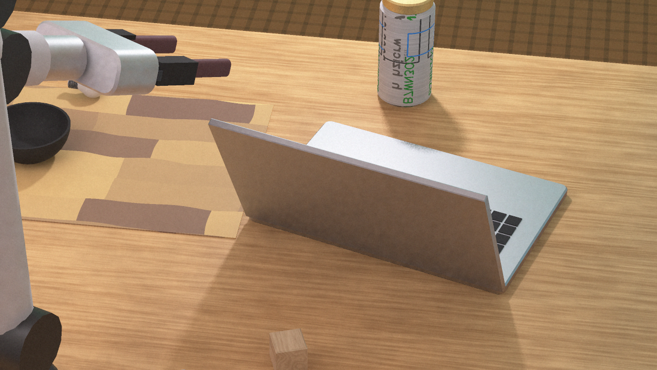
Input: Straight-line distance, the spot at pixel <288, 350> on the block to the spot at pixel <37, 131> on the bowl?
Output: roughly 0.53 meters
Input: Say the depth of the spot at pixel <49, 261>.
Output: roughly 2.1 meters
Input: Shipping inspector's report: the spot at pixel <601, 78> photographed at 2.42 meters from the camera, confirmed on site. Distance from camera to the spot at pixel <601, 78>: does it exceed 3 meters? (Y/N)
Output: N
